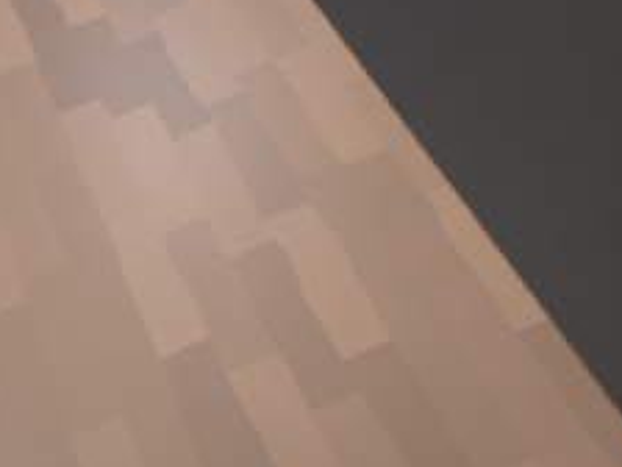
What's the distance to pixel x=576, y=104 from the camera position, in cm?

115cm

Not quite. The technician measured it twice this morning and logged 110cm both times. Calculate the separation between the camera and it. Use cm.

110cm

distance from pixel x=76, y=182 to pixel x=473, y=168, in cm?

89.6cm

